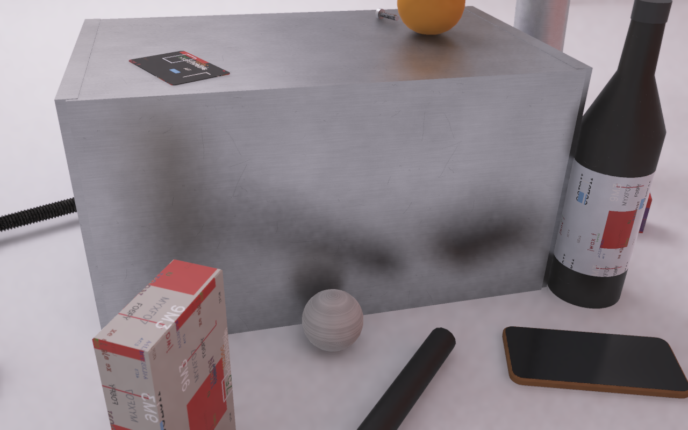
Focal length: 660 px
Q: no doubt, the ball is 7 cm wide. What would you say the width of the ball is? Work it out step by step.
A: Actual size: about 7.0 cm, as given
So the width is 7.0 cm.
